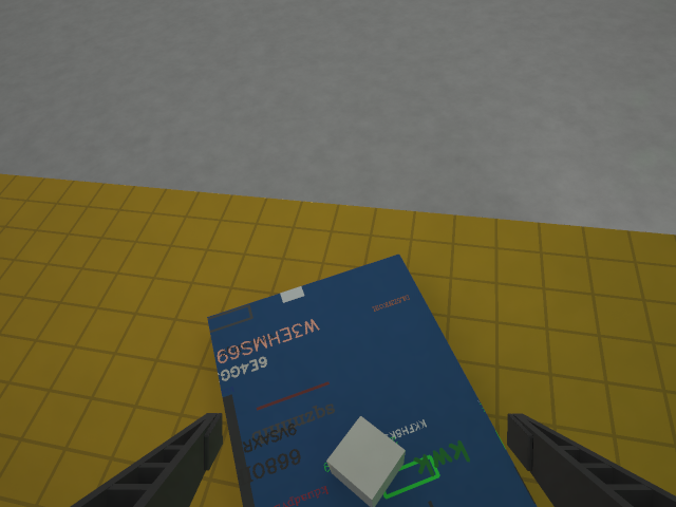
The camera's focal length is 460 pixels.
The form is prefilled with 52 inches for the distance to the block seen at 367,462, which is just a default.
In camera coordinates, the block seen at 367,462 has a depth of 9 inches.
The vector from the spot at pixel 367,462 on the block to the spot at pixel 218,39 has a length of 86 inches.
